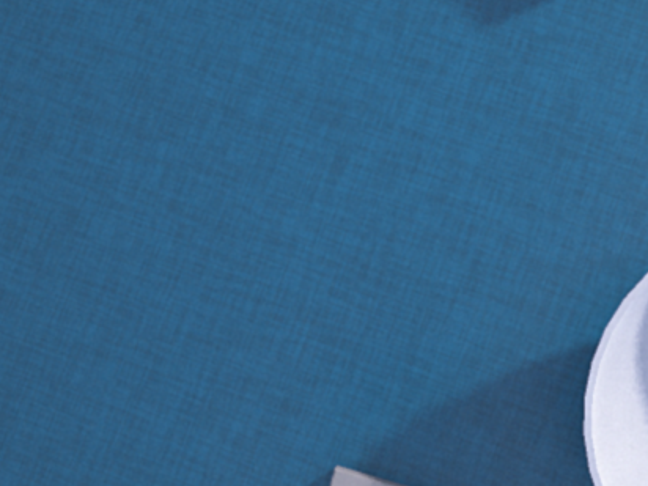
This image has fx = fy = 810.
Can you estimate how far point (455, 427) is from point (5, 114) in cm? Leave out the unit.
28.4
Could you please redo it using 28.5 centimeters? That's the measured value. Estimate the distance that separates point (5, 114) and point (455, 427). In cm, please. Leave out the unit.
28.5
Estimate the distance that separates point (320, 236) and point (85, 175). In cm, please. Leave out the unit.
12.7
